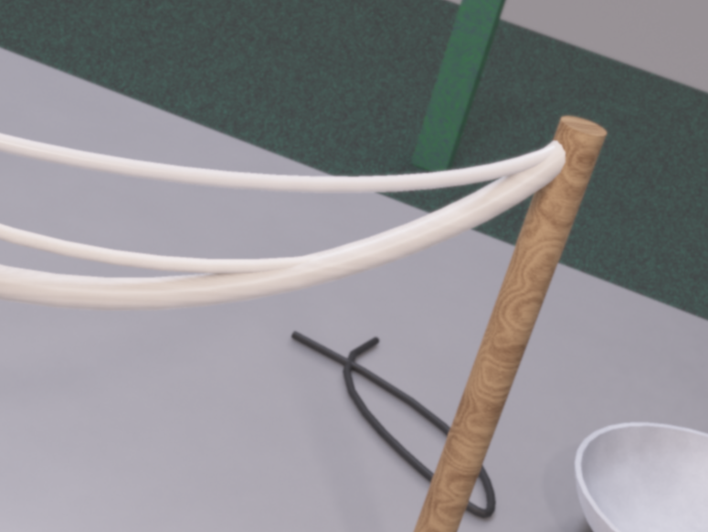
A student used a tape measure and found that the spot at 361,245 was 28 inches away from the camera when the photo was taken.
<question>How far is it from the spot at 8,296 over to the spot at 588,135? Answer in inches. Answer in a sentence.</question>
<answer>It comes to 11.9 inches.</answer>
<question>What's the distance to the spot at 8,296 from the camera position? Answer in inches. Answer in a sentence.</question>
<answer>The camera is 25.1 inches from the spot at 8,296.</answer>
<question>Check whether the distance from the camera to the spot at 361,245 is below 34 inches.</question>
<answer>Yes.</answer>
